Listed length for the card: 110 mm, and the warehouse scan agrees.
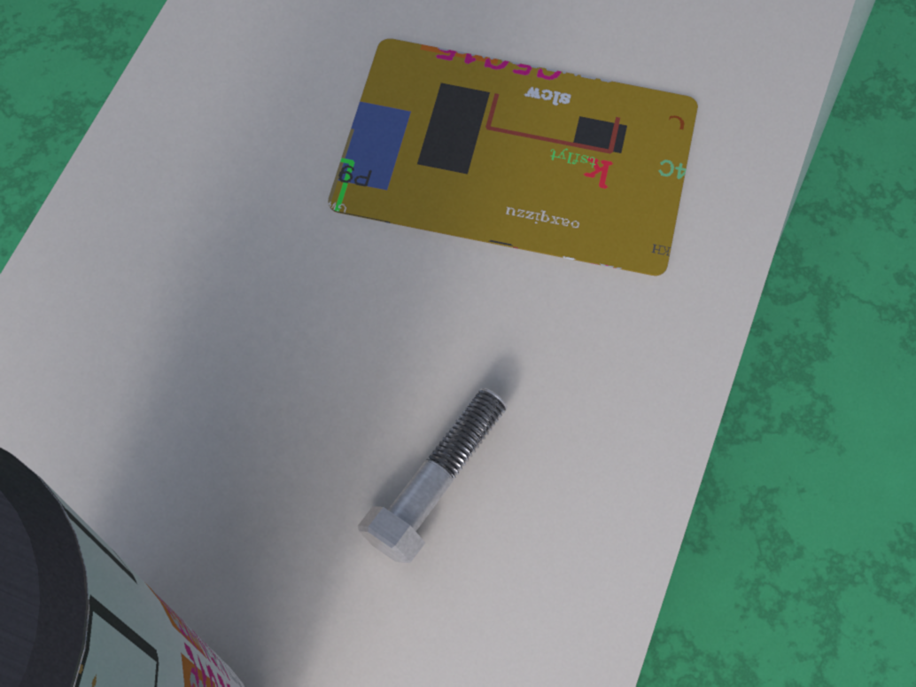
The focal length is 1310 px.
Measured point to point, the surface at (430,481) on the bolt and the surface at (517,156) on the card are 118 mm apart.
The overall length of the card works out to 110 mm.
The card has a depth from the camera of 426 mm.
